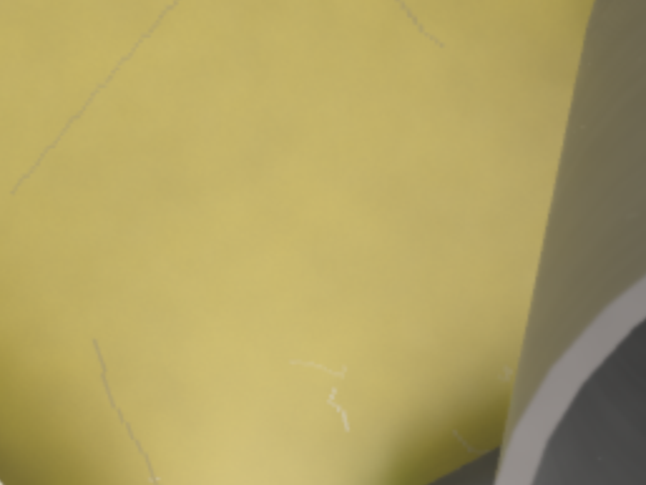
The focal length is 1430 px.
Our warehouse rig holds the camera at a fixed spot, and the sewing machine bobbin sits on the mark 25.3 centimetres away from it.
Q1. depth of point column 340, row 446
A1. About 25.5 centimetres

